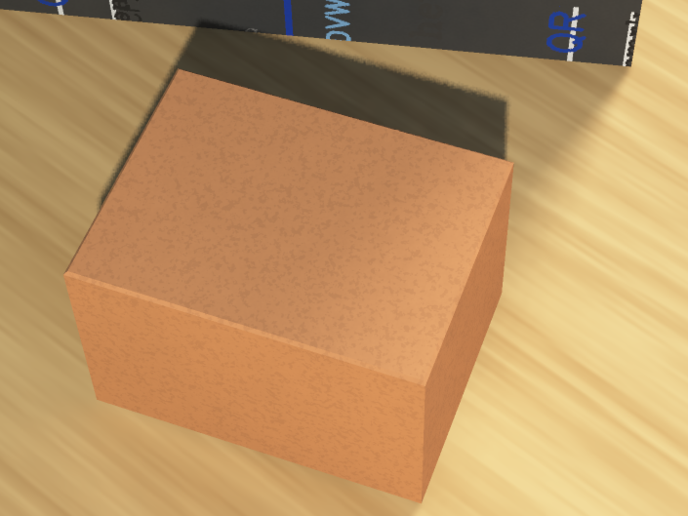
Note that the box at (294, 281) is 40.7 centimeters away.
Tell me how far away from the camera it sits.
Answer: Using the given value, 40.7 centimeters.
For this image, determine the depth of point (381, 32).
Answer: 51.8 centimeters.
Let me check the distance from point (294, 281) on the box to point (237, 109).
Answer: 5.2 centimeters
